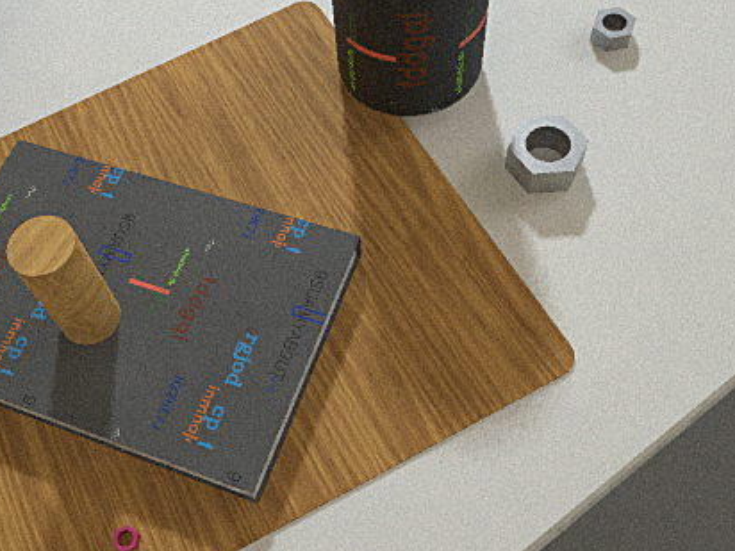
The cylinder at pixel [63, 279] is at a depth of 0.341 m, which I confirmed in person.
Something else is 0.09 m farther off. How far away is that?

That would be 0.431 m.

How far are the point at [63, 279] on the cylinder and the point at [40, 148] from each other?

I get 0.128 m.

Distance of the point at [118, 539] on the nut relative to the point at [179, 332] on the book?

0.09 m

